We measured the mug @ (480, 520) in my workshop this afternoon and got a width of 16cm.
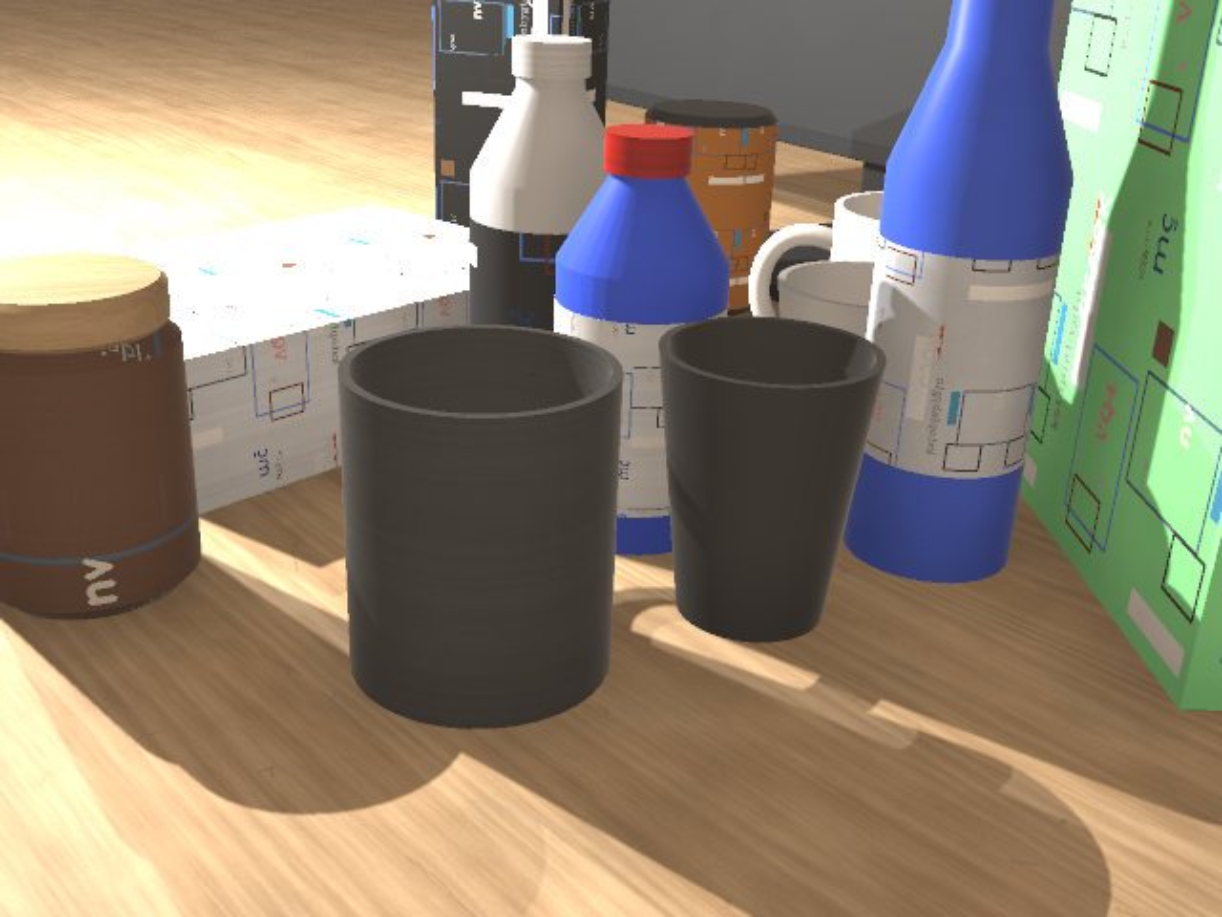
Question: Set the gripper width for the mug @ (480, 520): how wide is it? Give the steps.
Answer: True size = 16.0 cm, as given
There's nothing to calculate: the width is 16.0 cm.
